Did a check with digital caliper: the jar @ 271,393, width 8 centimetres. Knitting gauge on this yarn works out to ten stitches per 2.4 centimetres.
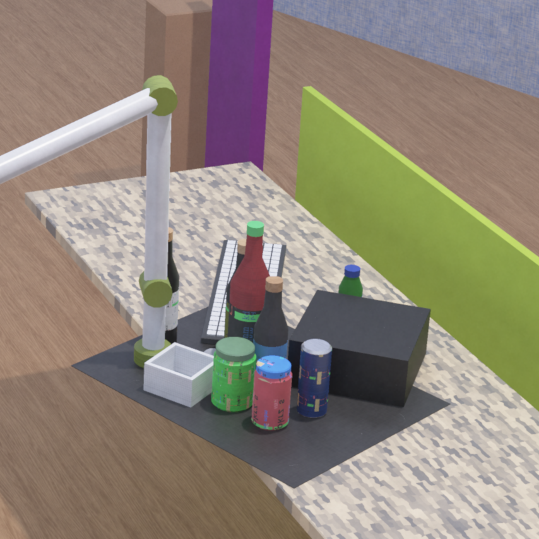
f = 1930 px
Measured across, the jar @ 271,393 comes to 8 centimetres.
